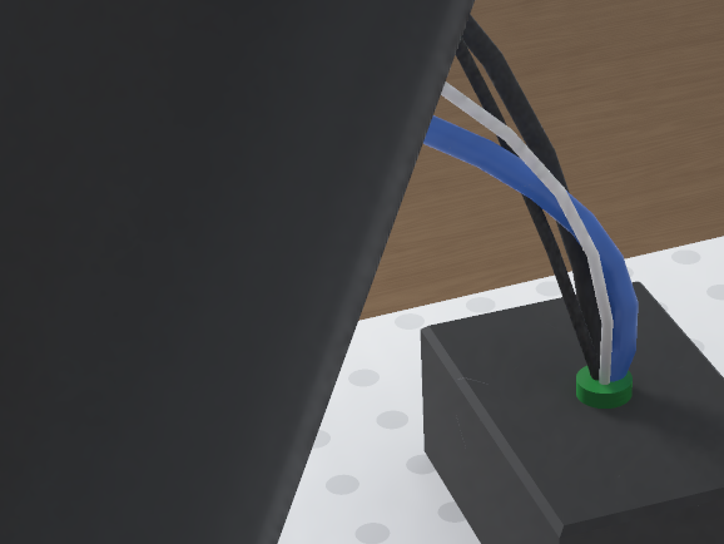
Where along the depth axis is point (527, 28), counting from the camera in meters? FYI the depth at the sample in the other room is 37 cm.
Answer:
2.438
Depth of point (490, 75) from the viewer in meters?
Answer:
0.556
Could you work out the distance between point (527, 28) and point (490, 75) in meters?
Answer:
1.902
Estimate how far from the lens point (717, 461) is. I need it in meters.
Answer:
0.551
